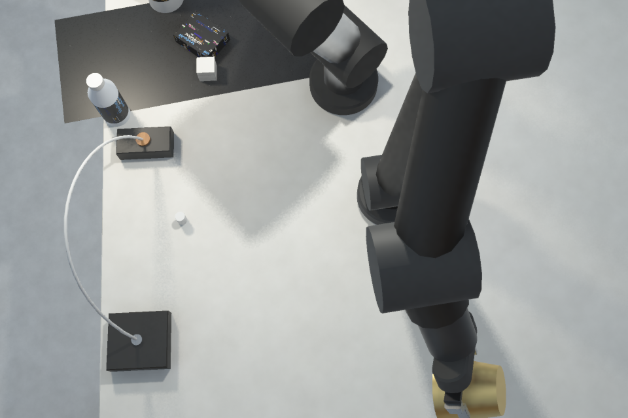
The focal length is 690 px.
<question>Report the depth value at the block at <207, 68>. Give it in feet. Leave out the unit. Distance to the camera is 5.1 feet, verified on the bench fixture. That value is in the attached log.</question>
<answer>5.1</answer>
